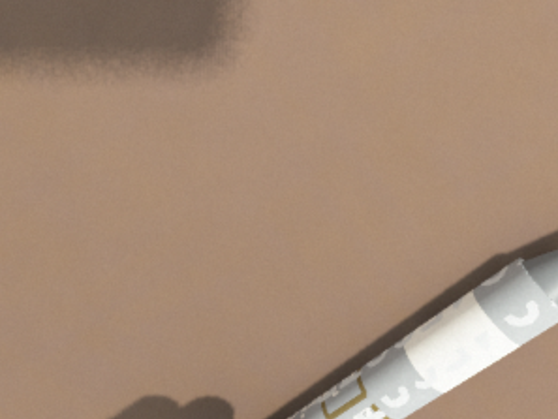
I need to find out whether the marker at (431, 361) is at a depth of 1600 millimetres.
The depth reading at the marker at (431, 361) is 109 millimetres.
